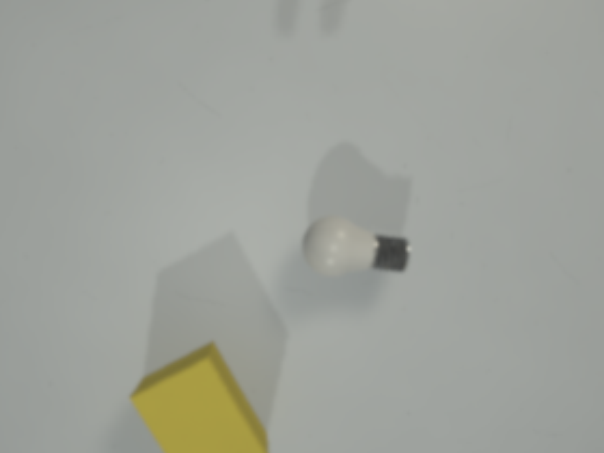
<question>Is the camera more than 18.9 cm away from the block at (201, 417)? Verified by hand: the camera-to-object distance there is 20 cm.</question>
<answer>yes</answer>
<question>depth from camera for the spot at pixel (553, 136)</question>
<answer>24.8 cm</answer>
